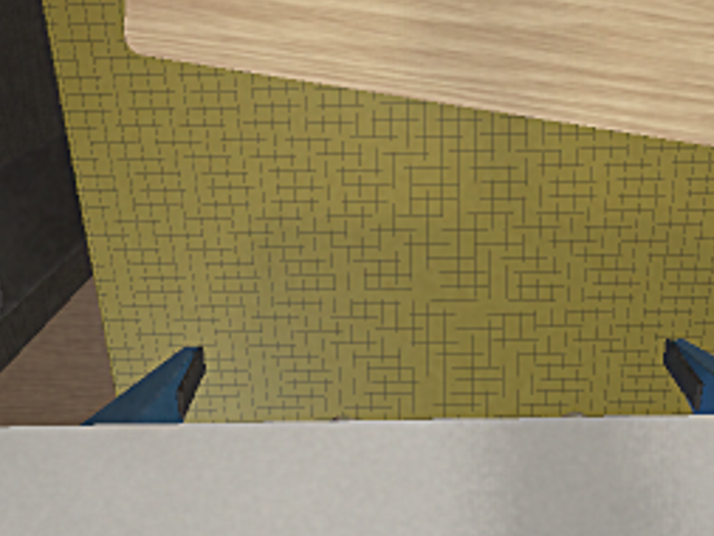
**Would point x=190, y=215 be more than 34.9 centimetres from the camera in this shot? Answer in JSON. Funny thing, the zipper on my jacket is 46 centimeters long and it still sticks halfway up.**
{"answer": true}

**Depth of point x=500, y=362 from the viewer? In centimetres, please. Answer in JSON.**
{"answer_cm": 49.5}

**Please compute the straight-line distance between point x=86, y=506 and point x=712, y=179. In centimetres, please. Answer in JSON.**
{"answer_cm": 43.4}

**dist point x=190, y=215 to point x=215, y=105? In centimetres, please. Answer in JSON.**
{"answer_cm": 7.6}

